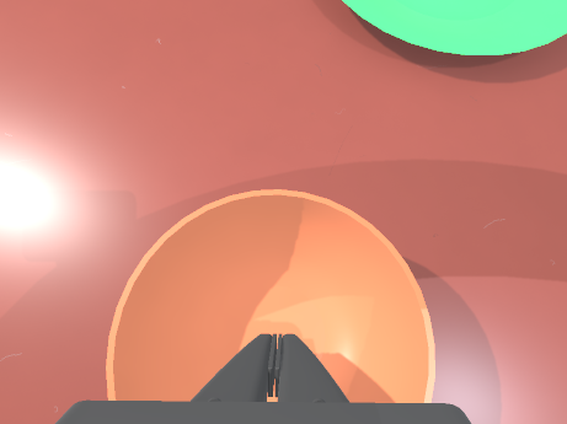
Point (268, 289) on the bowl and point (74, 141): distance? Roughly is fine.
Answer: around 17 centimeters
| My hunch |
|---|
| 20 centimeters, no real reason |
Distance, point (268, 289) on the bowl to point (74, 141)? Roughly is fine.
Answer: around 17 centimeters
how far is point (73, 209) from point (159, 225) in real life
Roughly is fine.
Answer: around 6 centimeters
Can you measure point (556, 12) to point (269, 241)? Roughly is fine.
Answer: around 28 centimeters
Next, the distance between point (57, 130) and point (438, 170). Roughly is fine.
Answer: around 27 centimeters
